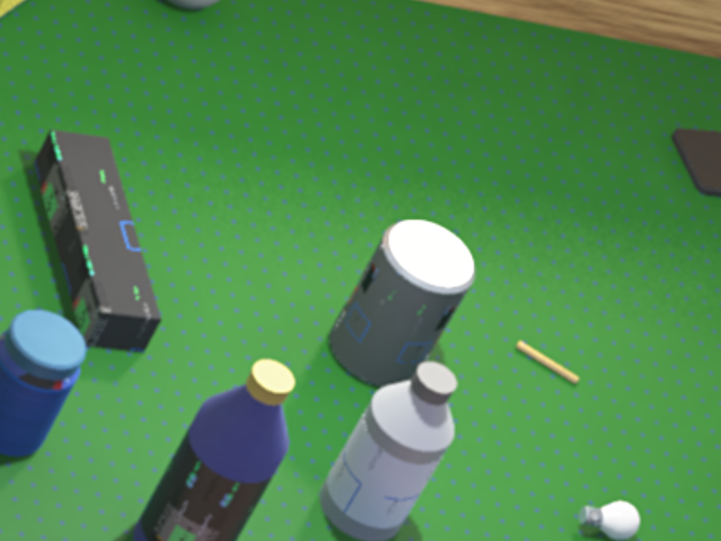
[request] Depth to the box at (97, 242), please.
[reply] 3.68 m
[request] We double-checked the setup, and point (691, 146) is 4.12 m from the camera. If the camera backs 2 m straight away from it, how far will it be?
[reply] 6.12 m
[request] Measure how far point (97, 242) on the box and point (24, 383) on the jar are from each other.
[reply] 0.23 m
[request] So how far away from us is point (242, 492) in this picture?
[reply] 3.46 m
